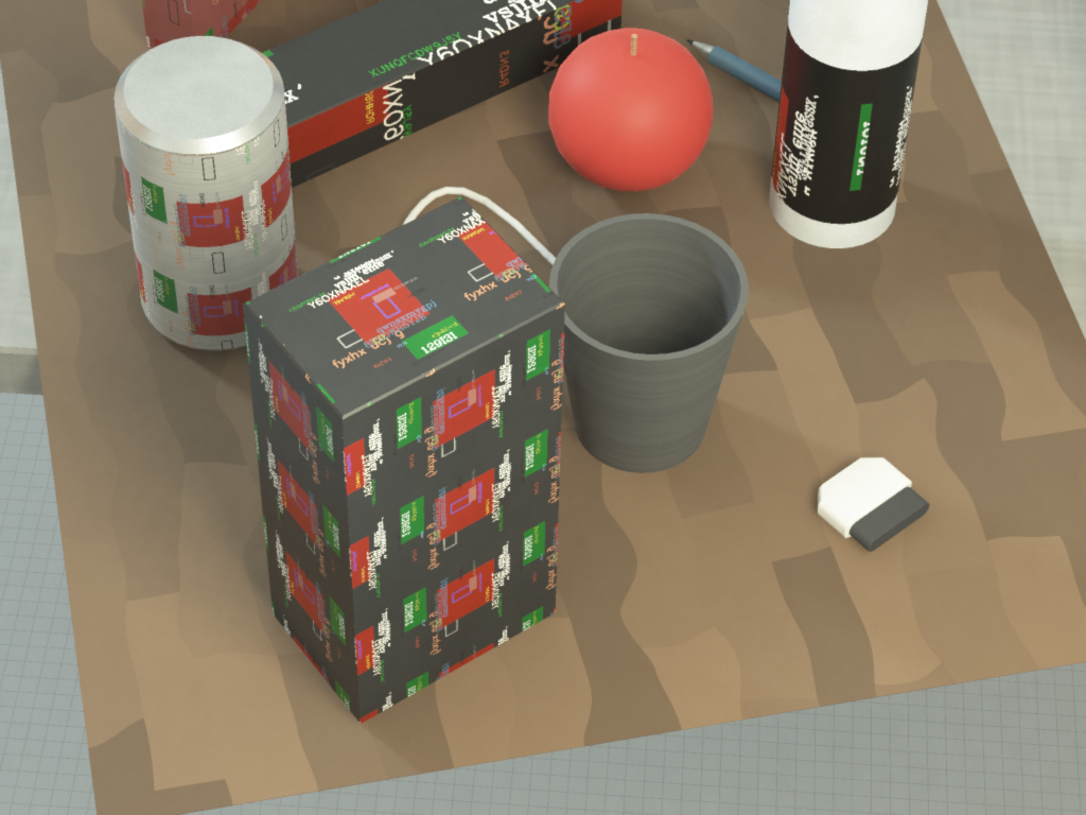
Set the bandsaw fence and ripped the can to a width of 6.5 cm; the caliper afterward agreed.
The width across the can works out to 6.5 cm.
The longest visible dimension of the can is 13.3 cm.
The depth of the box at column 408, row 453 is 98.1 cm.
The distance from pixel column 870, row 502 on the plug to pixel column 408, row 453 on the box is 23.8 cm.
